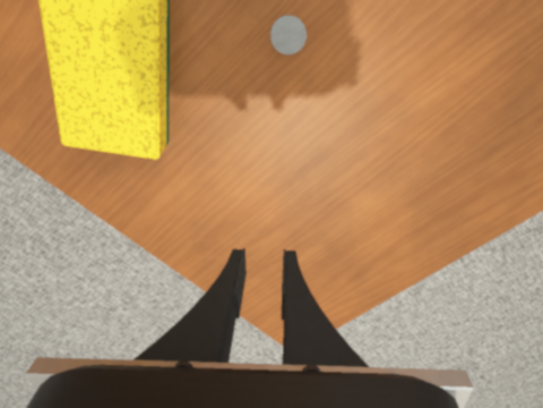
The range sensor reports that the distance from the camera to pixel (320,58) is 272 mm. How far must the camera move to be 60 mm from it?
212 mm
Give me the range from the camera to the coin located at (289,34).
about 262 mm
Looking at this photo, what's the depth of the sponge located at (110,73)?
about 251 mm
